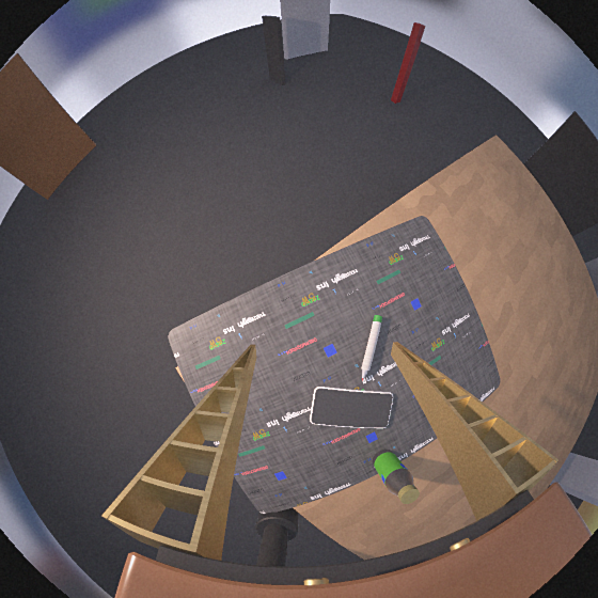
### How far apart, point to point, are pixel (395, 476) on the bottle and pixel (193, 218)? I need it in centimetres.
133 cm

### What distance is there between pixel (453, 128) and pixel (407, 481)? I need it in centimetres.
225 cm

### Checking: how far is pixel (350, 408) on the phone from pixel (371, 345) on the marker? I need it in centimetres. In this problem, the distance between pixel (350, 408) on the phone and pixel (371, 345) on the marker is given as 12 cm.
12 cm

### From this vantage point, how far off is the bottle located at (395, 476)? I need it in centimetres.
27 cm

